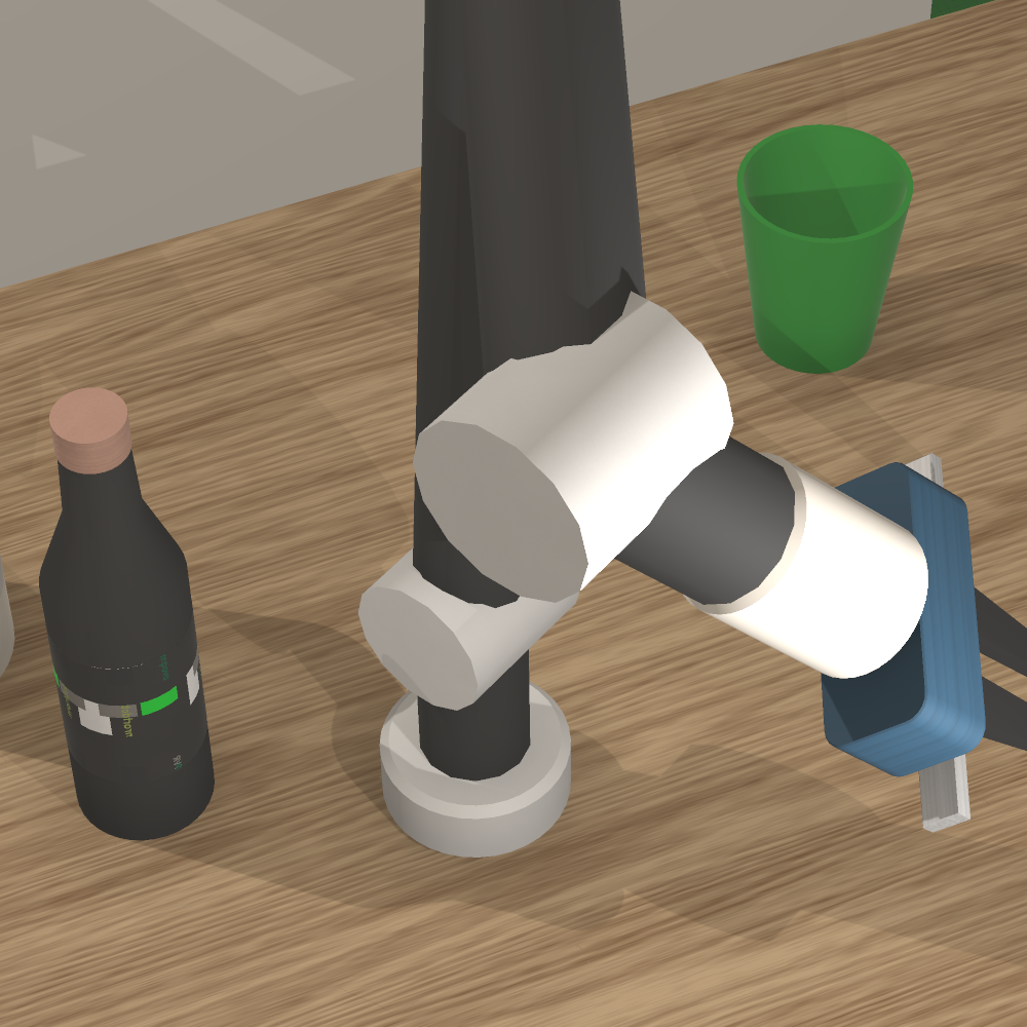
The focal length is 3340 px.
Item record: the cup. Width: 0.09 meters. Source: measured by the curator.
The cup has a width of 0.09 meters.
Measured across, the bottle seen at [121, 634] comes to 0.07 meters.
